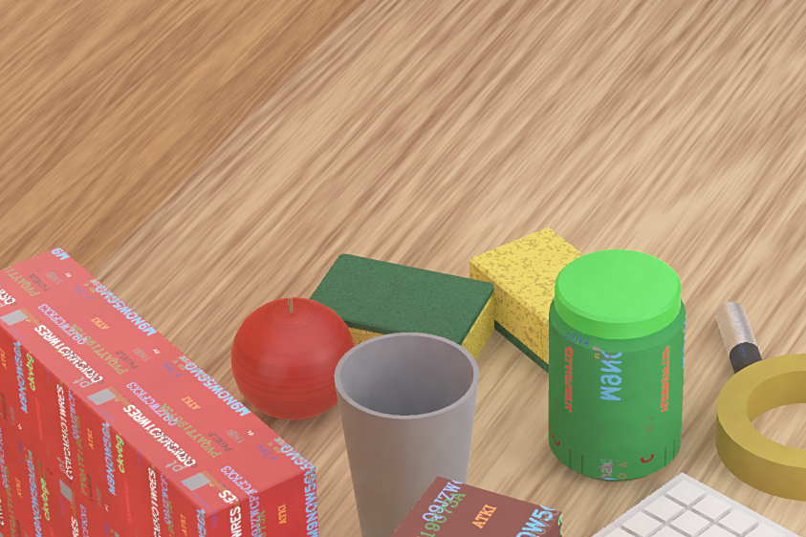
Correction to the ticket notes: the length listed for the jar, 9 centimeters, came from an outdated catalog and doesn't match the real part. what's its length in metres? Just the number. 0.13
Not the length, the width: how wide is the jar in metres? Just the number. 0.08
